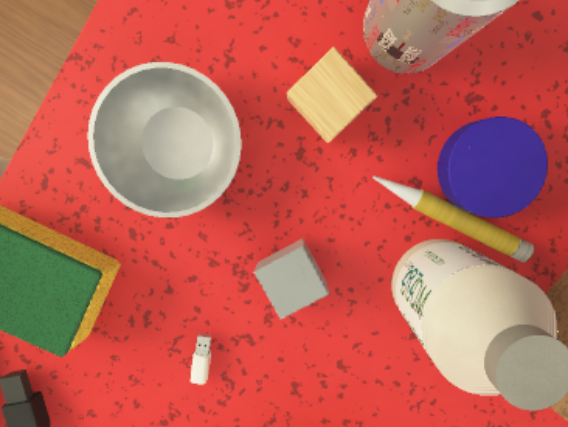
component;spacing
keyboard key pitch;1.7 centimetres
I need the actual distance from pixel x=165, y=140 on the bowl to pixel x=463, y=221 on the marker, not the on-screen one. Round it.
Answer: around 19 centimetres
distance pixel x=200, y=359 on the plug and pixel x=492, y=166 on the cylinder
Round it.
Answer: around 21 centimetres
